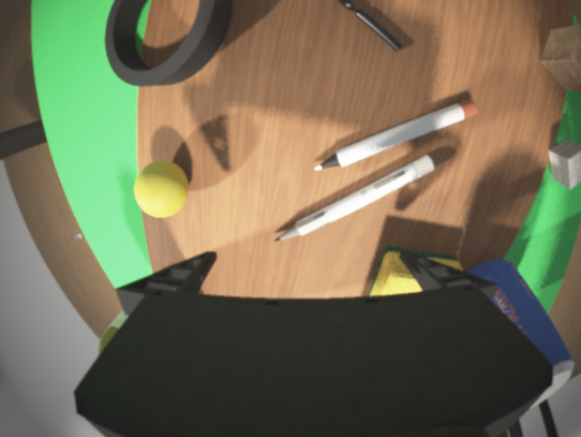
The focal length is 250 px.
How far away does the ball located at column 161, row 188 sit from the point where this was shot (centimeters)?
14 cm

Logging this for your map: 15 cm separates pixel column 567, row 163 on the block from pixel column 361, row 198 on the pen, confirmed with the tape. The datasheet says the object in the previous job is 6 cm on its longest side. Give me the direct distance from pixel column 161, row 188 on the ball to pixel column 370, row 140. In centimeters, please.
13 cm

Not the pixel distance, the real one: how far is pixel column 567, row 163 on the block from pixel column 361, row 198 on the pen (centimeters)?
15 cm

